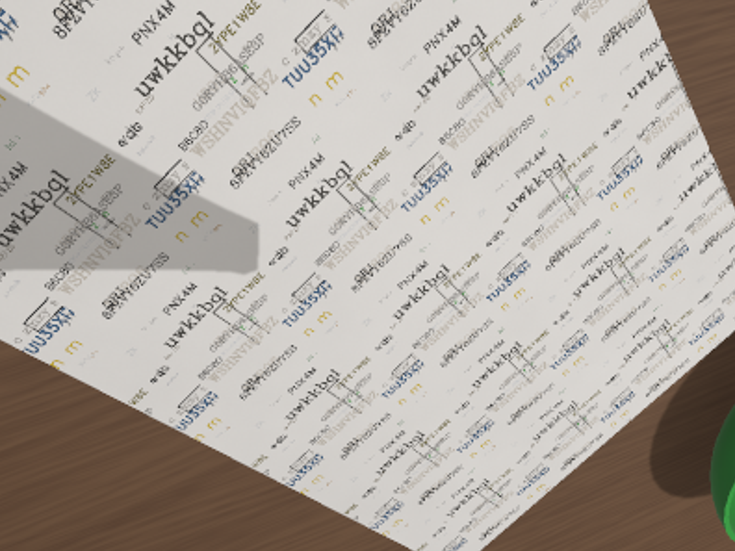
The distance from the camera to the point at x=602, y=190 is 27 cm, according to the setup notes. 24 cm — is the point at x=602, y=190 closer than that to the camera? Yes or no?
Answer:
No
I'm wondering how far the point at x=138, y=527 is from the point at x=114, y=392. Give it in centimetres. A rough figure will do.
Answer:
Roughly 8 cm
